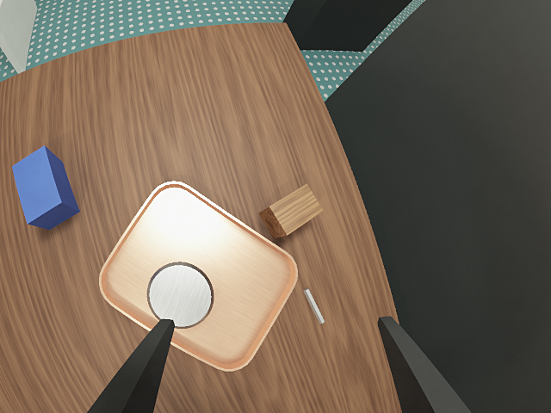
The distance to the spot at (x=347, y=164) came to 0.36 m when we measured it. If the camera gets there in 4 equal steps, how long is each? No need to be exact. That would be 0.09 m.
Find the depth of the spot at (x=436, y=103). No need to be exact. It's 0.46 m away.
